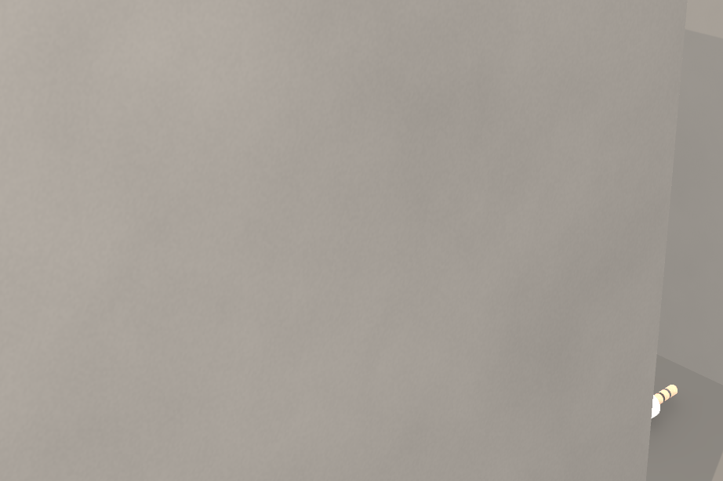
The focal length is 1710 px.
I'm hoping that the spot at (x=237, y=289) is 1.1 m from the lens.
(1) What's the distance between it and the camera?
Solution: The spot at (x=237, y=289) sits about 0.276 m away.
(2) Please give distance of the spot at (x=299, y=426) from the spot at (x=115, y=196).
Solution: Approximately 0.067 m.
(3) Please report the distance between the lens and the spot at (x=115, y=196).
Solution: I'd say 0.251 m.
